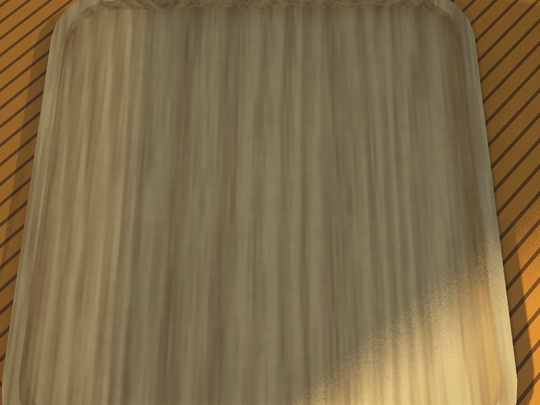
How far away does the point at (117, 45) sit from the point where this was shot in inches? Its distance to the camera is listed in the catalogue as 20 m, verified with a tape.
That 20 m doesn't fit this picture. I'd estimate 19.5 inches.
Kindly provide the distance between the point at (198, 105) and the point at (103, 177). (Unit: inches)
Just about 2.5 inches.
